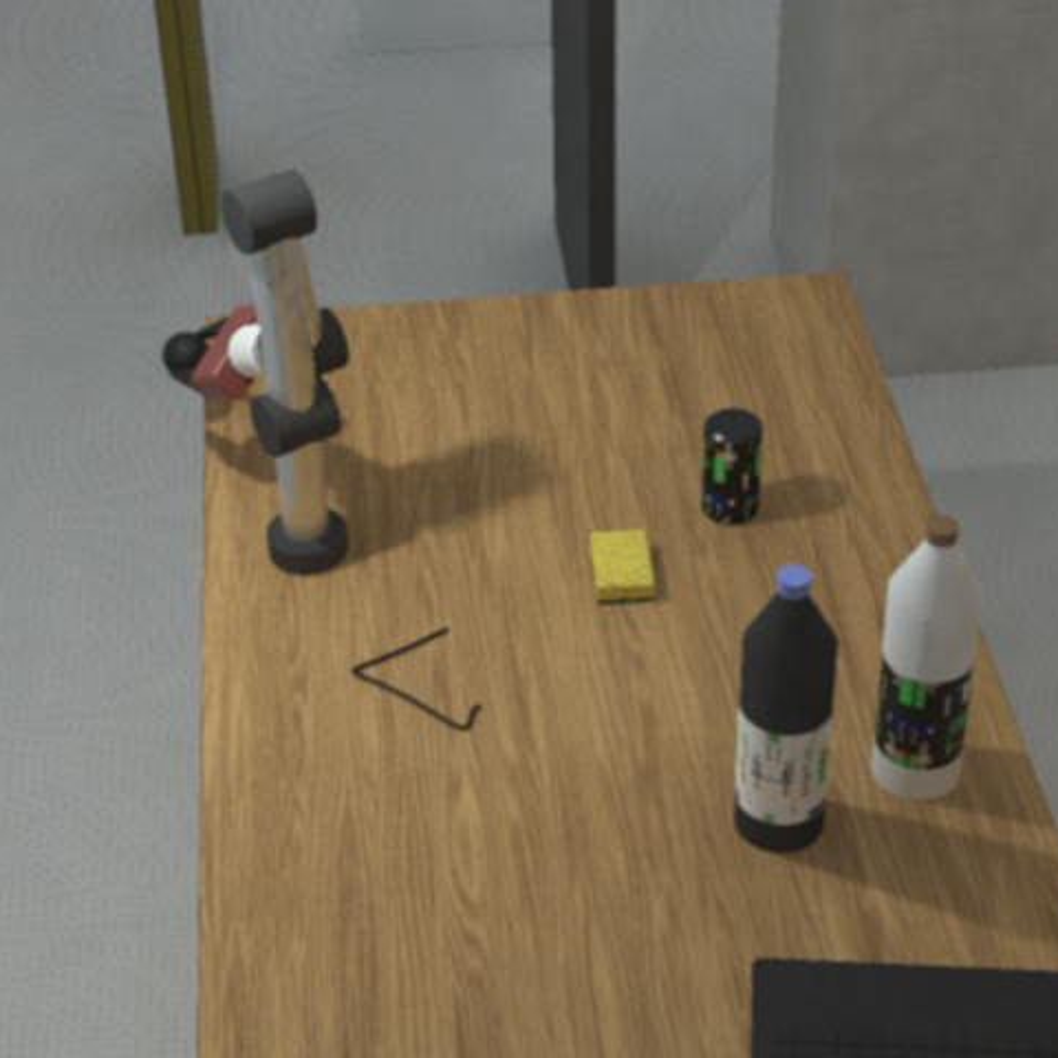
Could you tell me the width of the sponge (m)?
0.07
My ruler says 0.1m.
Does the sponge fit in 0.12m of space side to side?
yes
